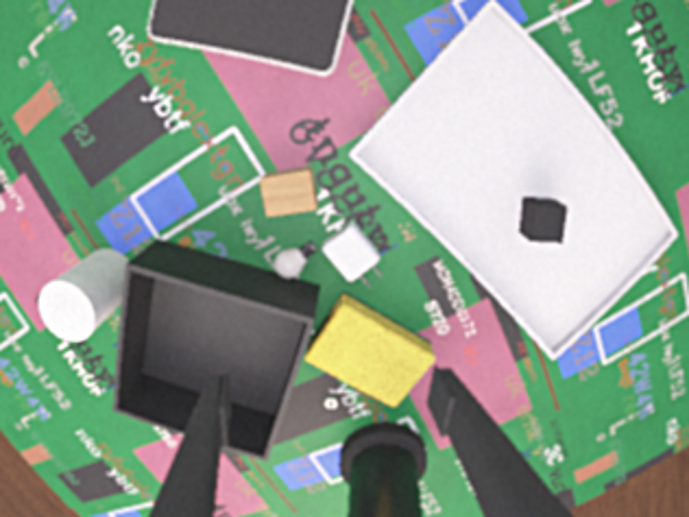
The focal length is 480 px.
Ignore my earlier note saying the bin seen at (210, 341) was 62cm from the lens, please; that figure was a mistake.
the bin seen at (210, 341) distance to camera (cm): 42.3
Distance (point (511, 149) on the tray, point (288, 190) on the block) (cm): 17.8
